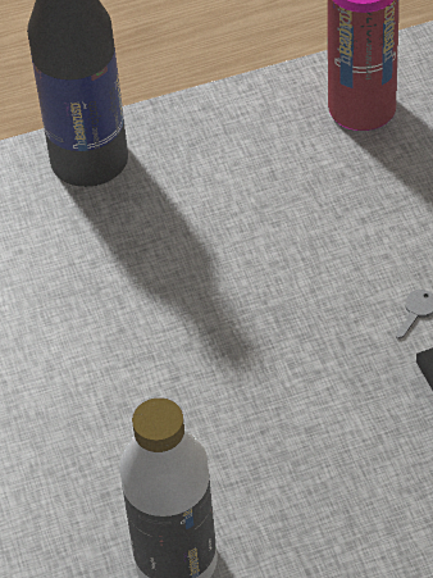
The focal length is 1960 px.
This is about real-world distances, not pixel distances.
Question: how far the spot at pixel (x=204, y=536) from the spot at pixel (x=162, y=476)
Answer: ~7.8 cm

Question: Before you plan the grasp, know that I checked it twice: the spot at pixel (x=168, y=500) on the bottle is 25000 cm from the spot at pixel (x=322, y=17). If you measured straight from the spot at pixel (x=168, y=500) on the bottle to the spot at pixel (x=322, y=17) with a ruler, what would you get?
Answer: It looks closer to 183.2 cm, so I'd double-check that 25000 cm.

